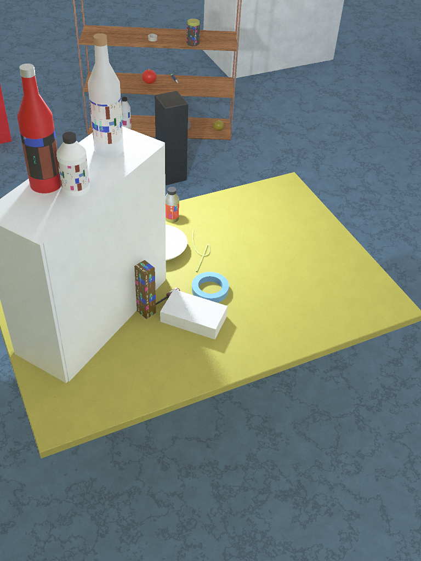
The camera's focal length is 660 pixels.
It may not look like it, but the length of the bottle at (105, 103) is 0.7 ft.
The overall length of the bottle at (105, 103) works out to 0.7 ft.
